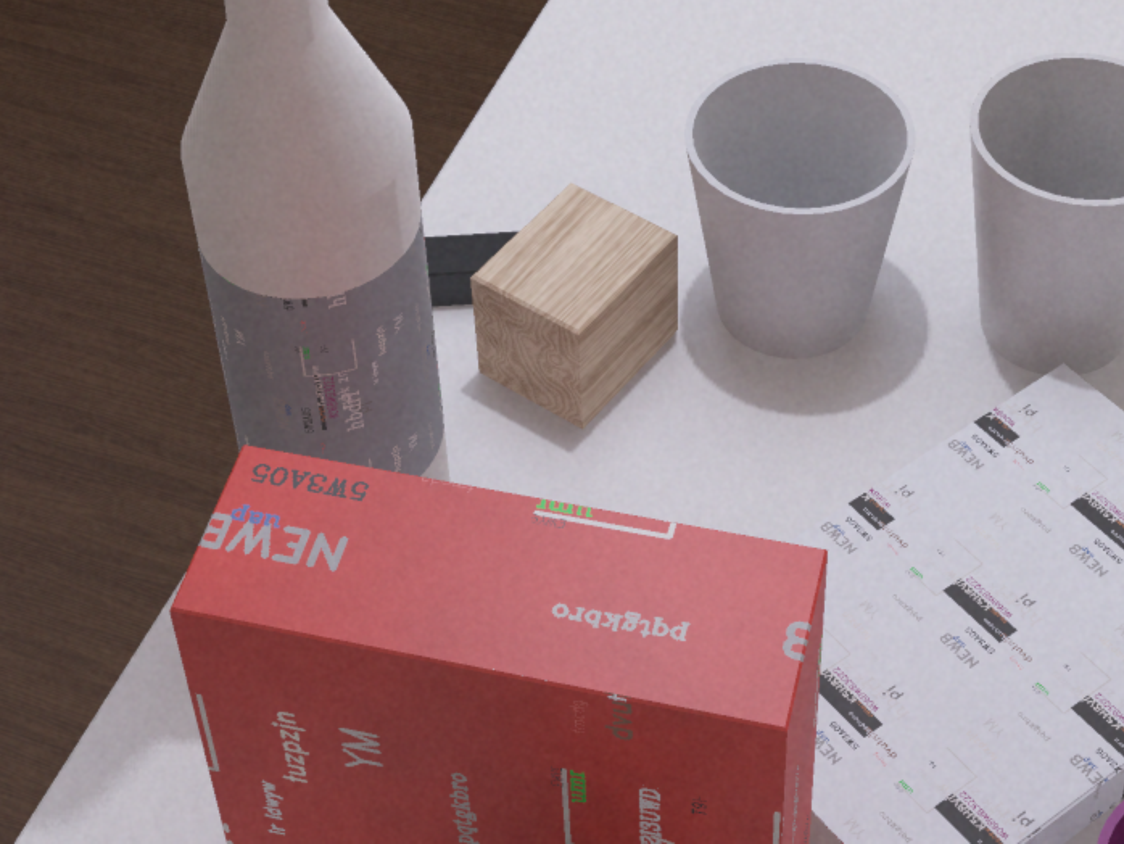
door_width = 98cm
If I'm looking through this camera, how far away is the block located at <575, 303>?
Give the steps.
Actual span ~ 8.8 cm
Endpoints: (498, 383), (652, 222)
Span in the image = sqrt((652 - 498)**2 + (383 - 222)**2) = 223 px
Focal length ~ 2470 px
Distance from the camera = focal length * actual span / span in the image = 2470 * 8.8 / 223 = 97.5 cm
